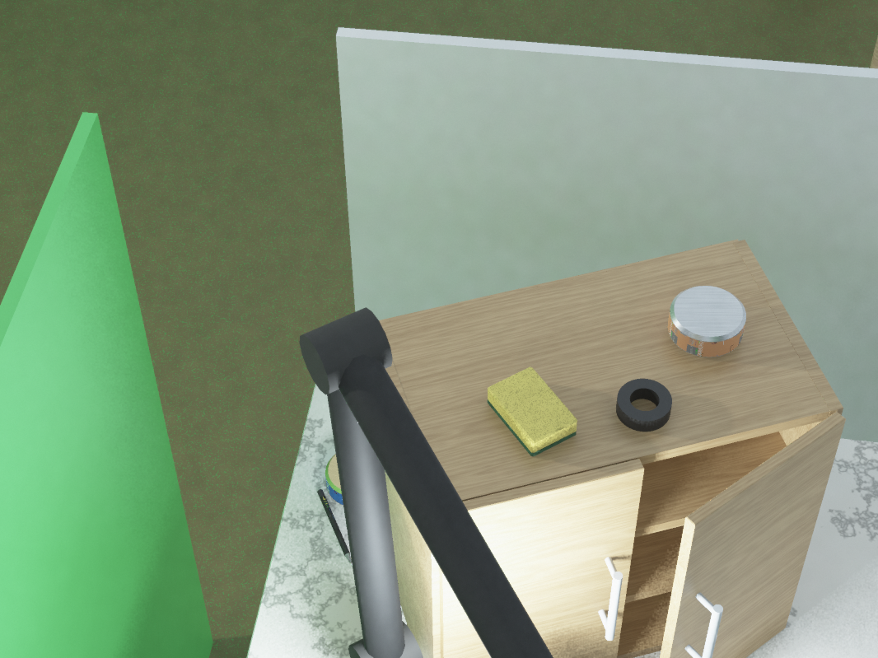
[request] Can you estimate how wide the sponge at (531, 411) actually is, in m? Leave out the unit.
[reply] 0.06
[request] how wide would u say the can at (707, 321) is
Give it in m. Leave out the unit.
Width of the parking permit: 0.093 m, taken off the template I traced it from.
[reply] 0.08
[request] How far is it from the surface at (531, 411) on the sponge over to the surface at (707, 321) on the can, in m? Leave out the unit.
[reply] 0.23
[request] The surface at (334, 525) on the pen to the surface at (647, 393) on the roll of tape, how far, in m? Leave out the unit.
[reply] 0.6
